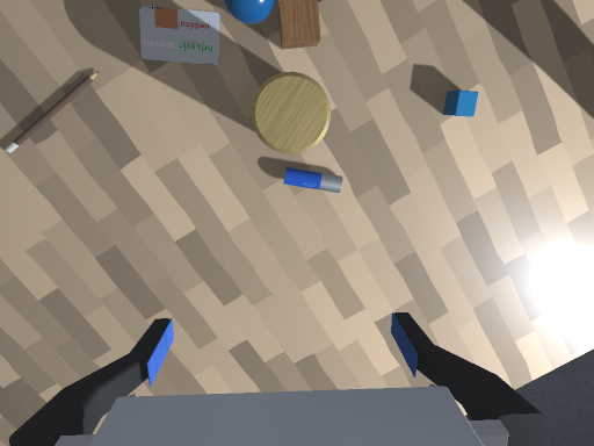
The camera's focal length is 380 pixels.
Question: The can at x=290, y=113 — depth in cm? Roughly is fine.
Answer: 35 centimeters

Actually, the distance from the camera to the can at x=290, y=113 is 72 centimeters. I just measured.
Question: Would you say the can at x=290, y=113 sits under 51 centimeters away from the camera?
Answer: Nope

